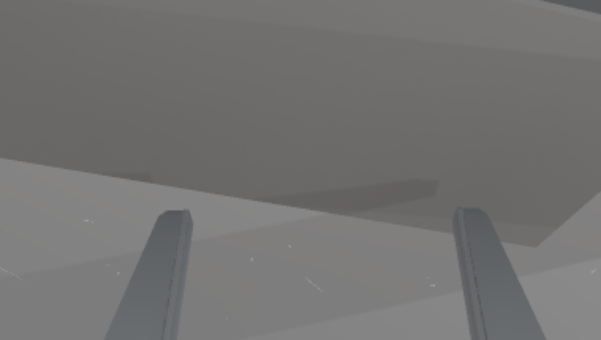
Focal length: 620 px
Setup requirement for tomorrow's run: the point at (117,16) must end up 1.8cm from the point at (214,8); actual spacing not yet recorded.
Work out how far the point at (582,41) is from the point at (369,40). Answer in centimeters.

3.6cm

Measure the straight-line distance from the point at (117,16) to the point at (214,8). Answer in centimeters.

1.7cm

